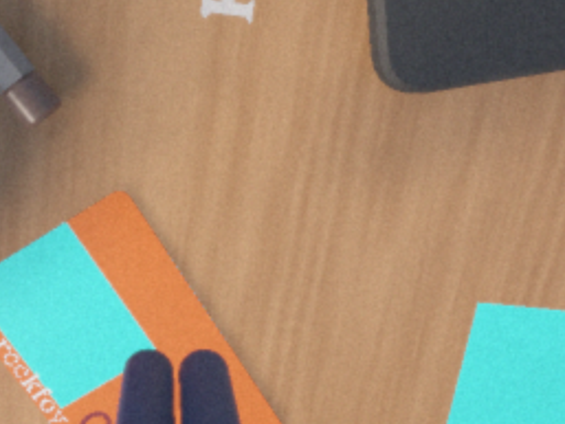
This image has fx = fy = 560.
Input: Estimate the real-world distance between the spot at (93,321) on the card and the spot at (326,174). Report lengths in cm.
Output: About 7.2 cm.
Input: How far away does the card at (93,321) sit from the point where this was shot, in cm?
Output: About 14.4 cm.
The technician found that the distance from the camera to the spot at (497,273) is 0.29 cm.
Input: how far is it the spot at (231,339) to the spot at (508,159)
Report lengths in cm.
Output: About 8.6 cm.
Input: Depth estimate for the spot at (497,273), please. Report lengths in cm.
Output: 0.29 cm can't be right. It looks like about 16.8 cm.
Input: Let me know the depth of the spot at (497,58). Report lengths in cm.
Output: About 14.2 cm.
